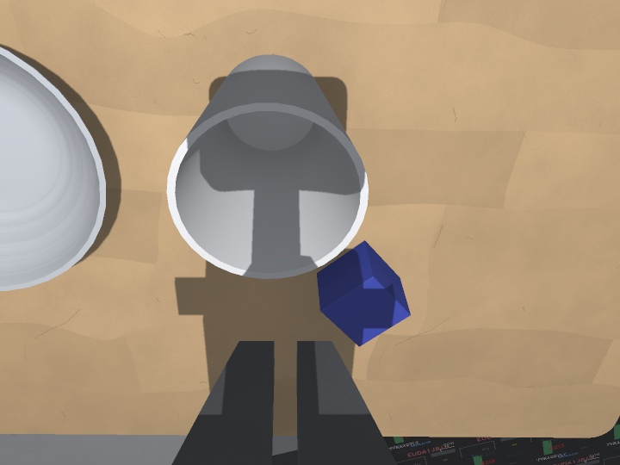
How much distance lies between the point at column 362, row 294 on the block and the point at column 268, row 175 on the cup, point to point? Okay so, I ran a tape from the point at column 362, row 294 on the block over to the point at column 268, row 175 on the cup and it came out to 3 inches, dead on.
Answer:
3 inches
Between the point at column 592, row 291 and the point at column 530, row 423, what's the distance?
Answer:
Straight line: 4 inches.
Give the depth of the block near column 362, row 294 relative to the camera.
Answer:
Depth: 11 inches.
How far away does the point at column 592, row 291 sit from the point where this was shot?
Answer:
It's 13 inches away.
